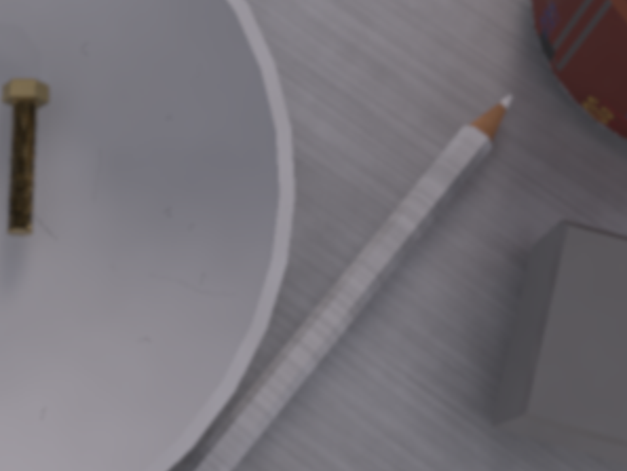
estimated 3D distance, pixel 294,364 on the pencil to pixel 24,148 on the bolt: 75 mm
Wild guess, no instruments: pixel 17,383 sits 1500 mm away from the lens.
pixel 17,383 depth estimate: 308 mm
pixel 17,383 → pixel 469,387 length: 98 mm
